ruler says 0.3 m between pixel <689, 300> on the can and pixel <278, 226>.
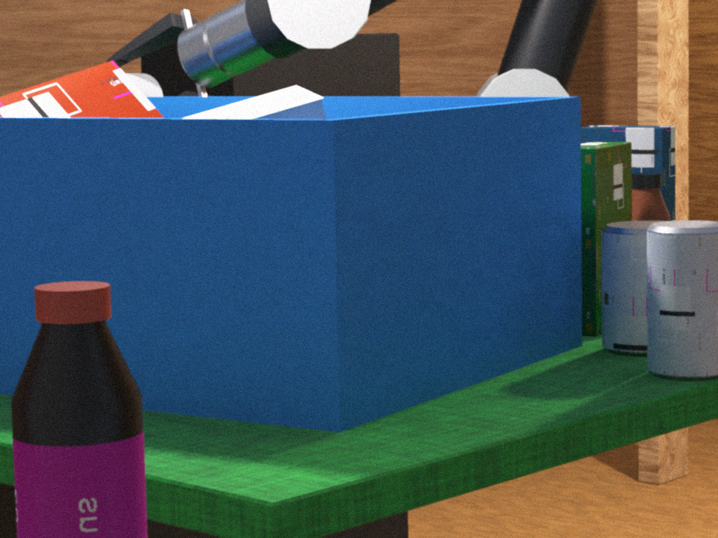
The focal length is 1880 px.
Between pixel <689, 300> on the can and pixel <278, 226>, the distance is 0.3 m.
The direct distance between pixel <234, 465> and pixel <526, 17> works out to 0.8 m.
